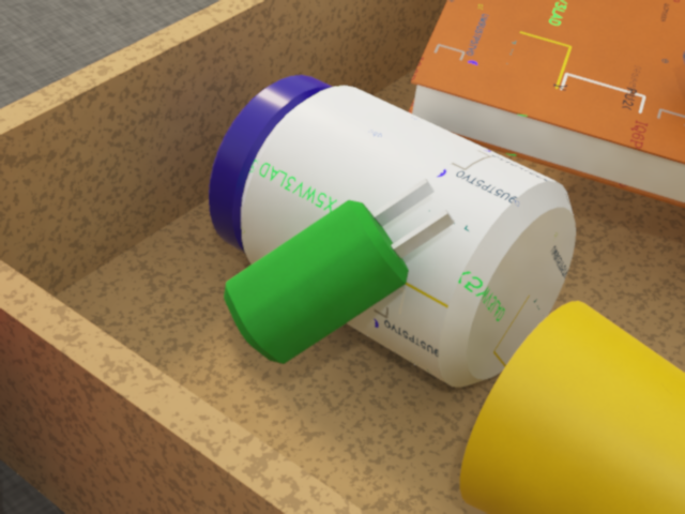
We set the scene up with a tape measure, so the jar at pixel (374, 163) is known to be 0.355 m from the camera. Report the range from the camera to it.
0.355 m.
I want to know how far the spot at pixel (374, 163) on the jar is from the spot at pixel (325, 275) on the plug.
It comes to 0.052 m.
